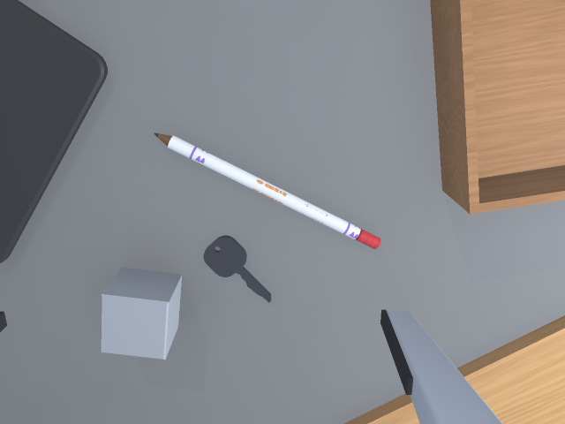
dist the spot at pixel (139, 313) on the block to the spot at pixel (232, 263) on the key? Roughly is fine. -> 6 centimetres
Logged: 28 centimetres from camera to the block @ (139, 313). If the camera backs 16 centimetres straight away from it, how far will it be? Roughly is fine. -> 44 centimetres
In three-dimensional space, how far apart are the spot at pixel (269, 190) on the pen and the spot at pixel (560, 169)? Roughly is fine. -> 17 centimetres
